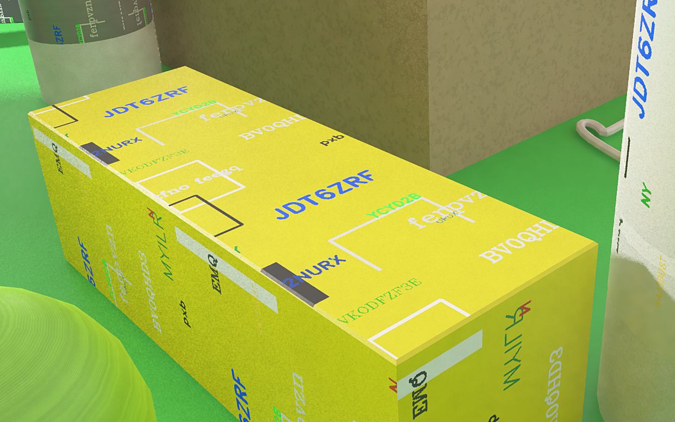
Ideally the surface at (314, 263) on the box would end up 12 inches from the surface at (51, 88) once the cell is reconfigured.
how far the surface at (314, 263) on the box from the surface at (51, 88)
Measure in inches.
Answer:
13.8 inches or so.
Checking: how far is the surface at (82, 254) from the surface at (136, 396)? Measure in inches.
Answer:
It comes to 5.9 inches.
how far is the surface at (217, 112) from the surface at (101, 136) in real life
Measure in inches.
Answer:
Around 1.6 inches.
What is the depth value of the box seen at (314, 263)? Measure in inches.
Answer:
About 8.4 inches from the camera.
